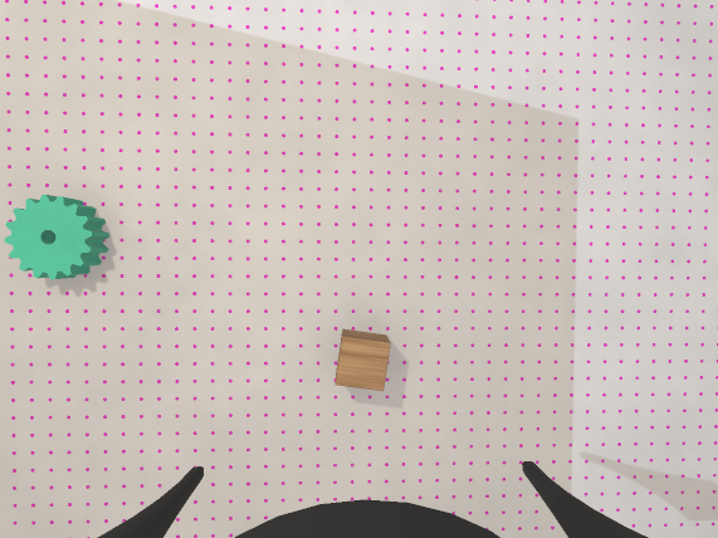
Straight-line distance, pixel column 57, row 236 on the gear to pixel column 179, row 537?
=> Around 0.222 meters.
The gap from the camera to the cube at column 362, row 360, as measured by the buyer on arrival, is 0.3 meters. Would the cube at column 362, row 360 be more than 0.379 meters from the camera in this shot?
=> No
